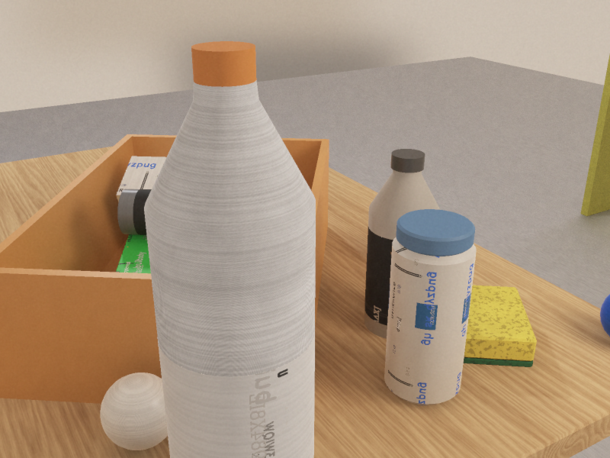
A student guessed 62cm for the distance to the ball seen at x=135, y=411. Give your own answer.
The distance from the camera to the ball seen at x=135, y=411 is 48cm.
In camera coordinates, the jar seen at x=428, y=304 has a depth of 51.2cm.
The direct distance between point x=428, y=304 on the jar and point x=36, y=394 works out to 33.3cm.
